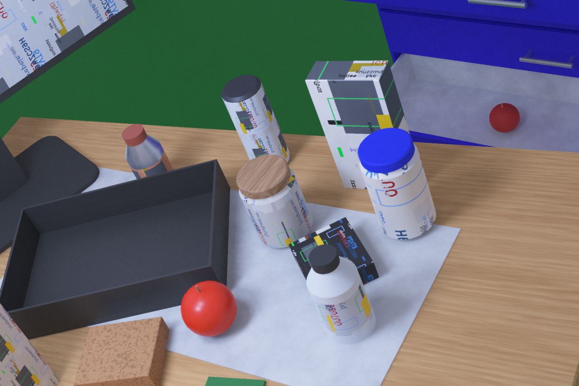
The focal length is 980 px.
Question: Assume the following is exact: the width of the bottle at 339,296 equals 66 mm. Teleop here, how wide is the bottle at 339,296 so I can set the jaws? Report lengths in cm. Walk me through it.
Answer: Real size ~ 6.6 cm, as given
No estimate is needed, so the answer is 6.6 cm.
